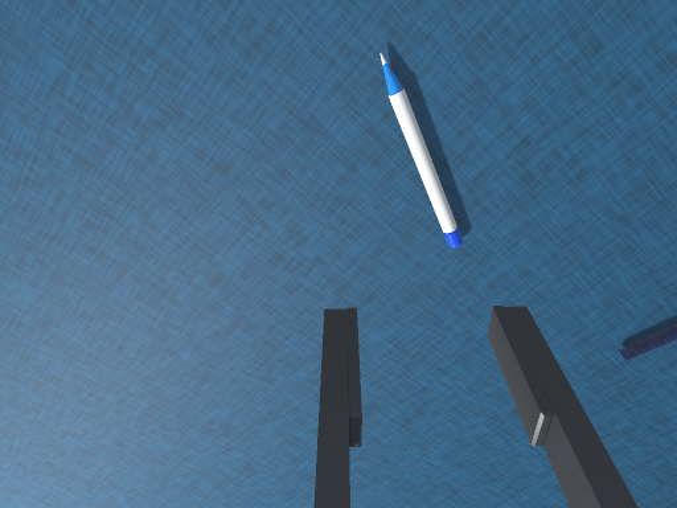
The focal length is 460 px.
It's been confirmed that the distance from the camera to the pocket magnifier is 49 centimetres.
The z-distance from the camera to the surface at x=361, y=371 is 27.4 centimetres.
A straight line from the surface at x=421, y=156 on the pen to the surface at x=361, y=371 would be 13.6 centimetres long.
